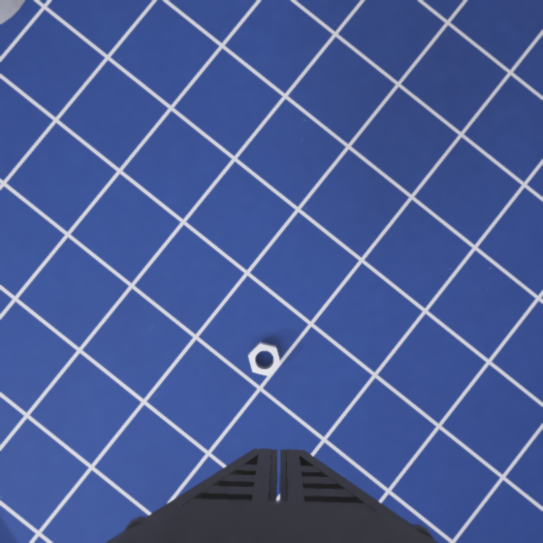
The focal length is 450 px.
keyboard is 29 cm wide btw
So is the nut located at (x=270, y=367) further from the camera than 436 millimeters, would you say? no
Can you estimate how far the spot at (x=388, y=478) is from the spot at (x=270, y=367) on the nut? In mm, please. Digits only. 113
